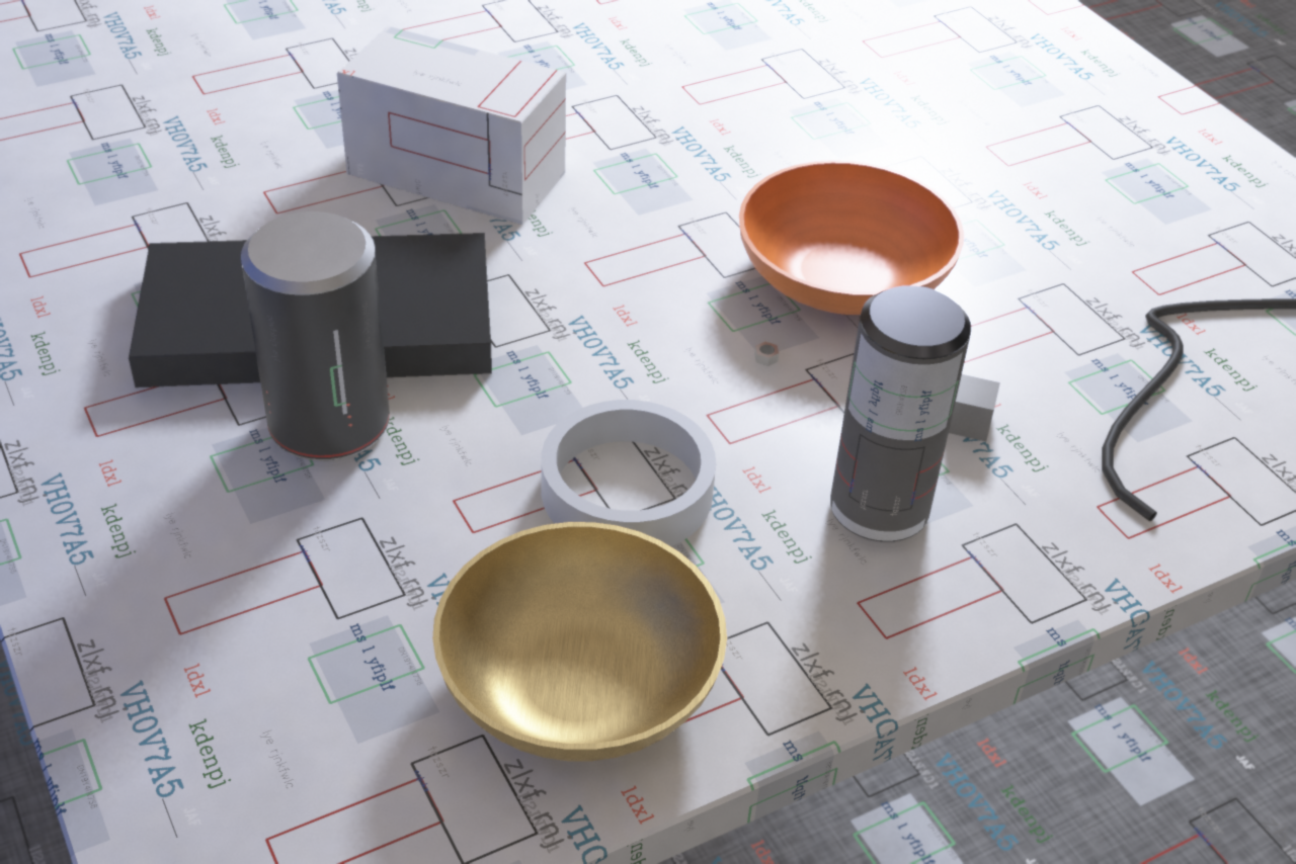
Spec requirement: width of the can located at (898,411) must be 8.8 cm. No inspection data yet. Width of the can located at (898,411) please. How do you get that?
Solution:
Depth ≈ 81.3 cm
Edge pixels: (846, 402), (949, 425)
Apparent size = sqrt((949 - 846)^2 + (425 - 402)^2) = 106 px
Focal length ≈ 1660 px
True size = depth * apparent size / focal length = 81.3 * 106 / 1660 = 5.2 cm
